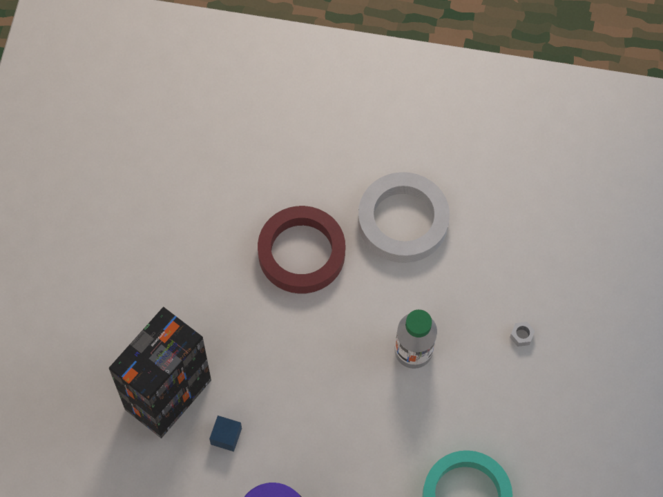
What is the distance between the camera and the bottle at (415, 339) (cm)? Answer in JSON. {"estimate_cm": 175}
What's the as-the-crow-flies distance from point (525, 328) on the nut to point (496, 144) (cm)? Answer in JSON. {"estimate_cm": 26}
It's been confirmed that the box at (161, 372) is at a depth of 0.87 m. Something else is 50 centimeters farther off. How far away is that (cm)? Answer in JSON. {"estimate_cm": 137}
